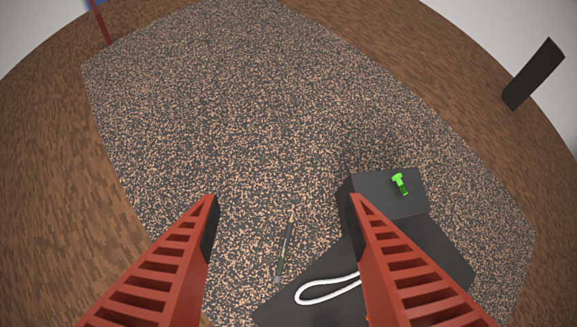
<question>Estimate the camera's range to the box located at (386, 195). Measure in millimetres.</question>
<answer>about 309 millimeters</answer>
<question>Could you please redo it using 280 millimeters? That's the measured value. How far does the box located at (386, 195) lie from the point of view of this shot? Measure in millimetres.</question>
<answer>280 millimeters</answer>
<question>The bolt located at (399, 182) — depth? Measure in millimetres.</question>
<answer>about 279 millimeters</answer>
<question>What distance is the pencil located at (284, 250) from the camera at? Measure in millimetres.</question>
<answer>about 305 millimeters</answer>
